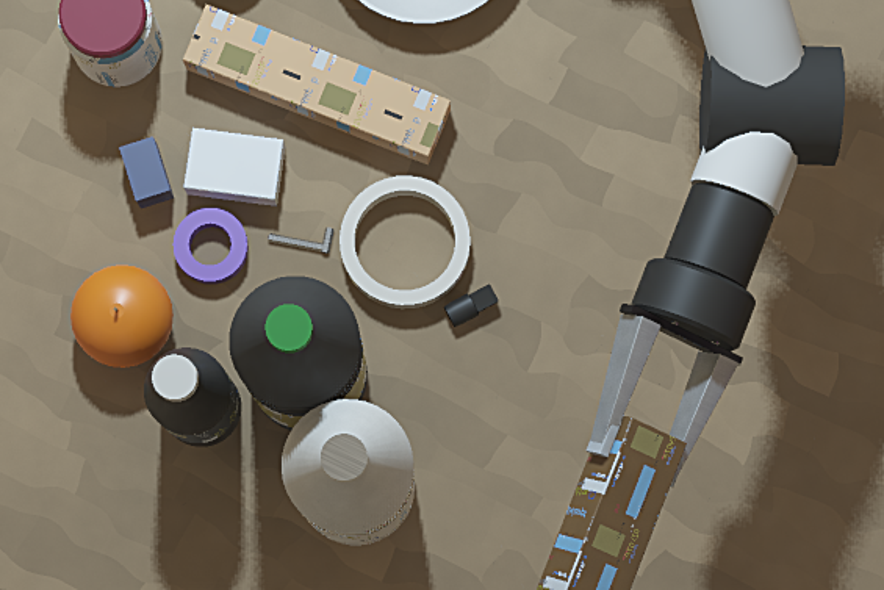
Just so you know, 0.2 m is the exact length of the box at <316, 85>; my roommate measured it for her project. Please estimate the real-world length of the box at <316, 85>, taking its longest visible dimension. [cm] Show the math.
Real span = 20.0 cm (your figure)
No estimate is needed, so the answer is 20.0 cm.
